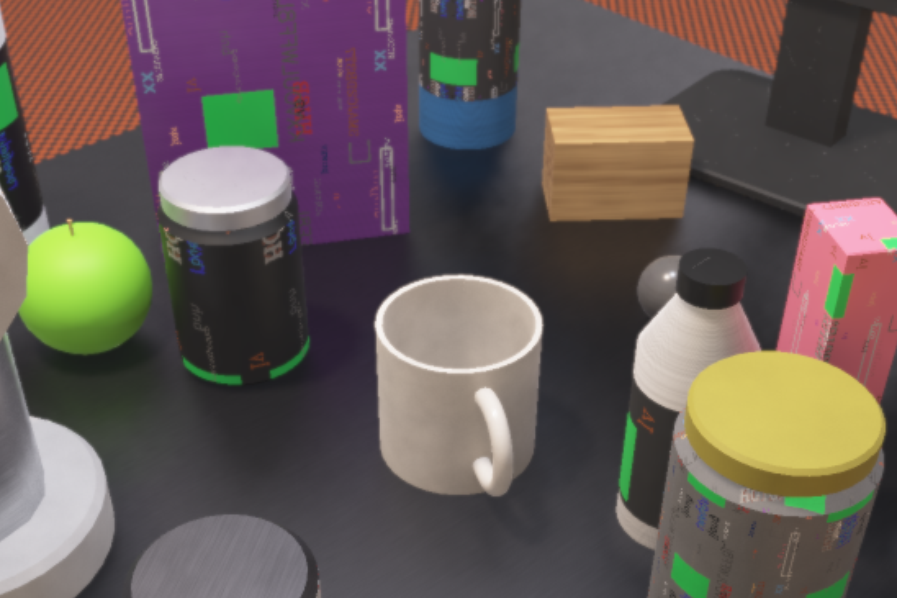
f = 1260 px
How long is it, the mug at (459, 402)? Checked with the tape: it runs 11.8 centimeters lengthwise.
11.8 centimeters
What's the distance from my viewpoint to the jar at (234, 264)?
67.9 centimeters
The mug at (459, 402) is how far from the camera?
62.6 centimeters
